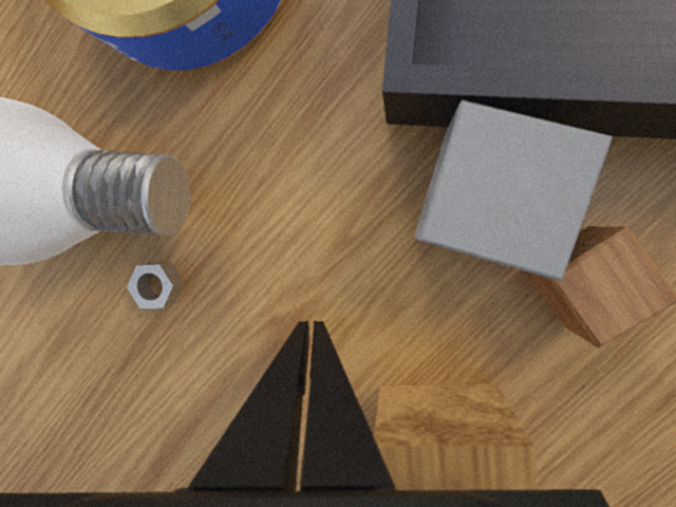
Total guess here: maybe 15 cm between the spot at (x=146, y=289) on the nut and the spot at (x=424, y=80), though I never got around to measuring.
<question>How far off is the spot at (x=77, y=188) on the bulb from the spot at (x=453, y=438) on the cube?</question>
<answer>12.6 cm.</answer>
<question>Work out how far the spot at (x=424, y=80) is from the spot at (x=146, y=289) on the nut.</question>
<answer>12.2 cm.</answer>
